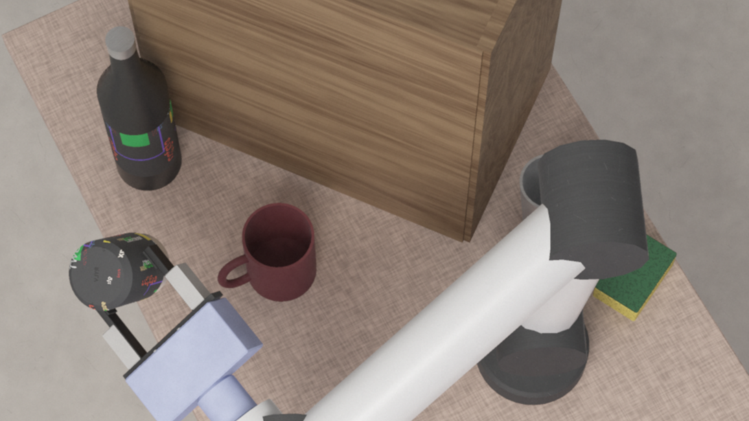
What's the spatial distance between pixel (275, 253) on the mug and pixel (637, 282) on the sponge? 1.3ft
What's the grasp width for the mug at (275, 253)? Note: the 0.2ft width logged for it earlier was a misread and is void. 0.3ft
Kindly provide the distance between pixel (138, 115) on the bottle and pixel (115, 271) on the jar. 0.9ft
